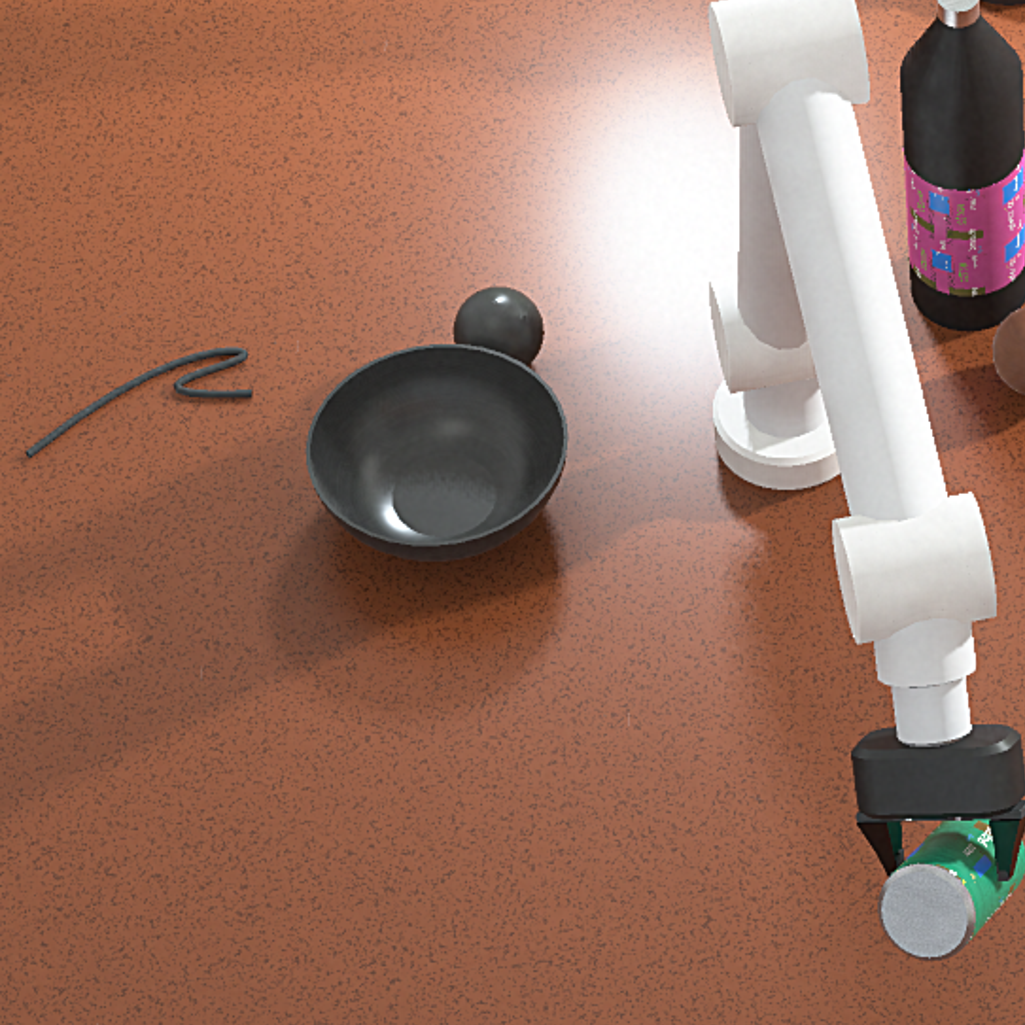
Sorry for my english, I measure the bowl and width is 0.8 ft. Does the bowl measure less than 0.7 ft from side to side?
no
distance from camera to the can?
roughly 17.6 ft
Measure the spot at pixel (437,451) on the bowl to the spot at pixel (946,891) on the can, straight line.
roughly 3.1 ft
